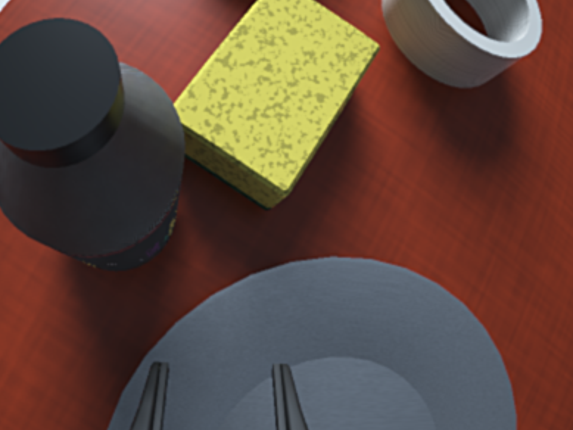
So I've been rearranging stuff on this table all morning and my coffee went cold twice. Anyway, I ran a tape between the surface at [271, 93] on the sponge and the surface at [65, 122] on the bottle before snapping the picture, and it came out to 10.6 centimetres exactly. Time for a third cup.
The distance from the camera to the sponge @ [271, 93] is 16 centimetres.
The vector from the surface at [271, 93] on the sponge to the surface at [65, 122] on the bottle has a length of 10.6 centimetres.
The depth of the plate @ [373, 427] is 17.6 centimetres.
